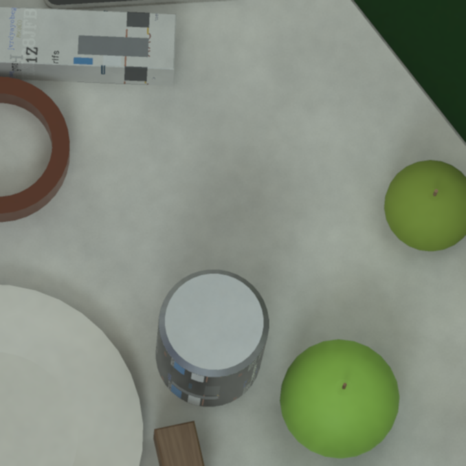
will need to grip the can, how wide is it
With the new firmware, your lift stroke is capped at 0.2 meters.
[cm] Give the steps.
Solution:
Depth ≈ 212.2 cm
Endpoints: (158, 327), (264, 348)
Size in pixels = √((264 - 158)² + (348 - 327)²) = 108 px
Focal length ≈ 3170 px
Real size = depth × size in pixels / focal length = 212.2 × 108 / 3170 = 7.2 cm
